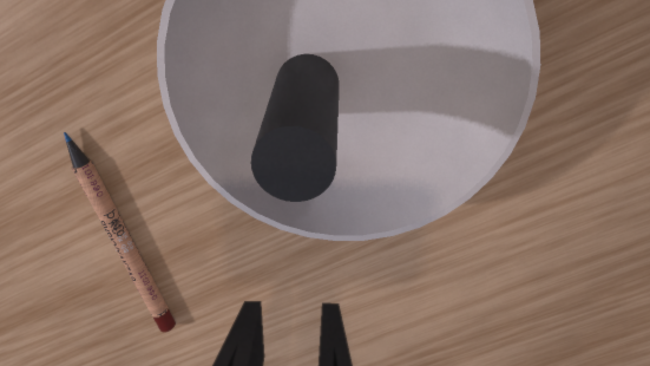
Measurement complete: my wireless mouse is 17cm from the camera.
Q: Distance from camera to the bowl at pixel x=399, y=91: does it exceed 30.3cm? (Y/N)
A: N
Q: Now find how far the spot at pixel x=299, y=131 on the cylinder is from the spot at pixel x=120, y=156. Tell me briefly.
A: ~13.6cm
